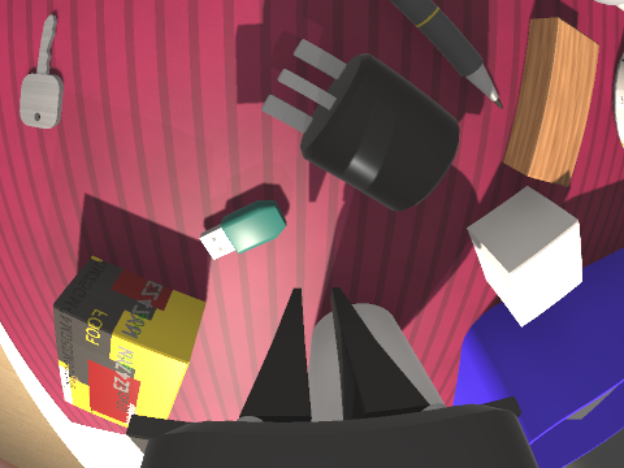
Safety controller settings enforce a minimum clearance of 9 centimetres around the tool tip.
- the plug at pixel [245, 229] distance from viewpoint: 12.6 centimetres.
